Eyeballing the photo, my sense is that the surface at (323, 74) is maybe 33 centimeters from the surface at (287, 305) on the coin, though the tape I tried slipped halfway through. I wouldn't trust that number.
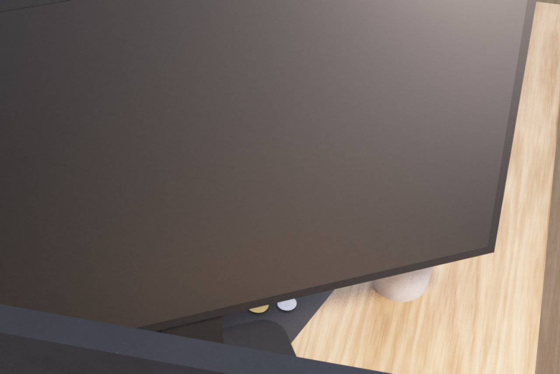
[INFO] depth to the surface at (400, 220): 114.3 centimeters.
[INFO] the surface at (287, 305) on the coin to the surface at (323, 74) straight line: 40.2 centimeters.
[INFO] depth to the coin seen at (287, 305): 133.3 centimeters.
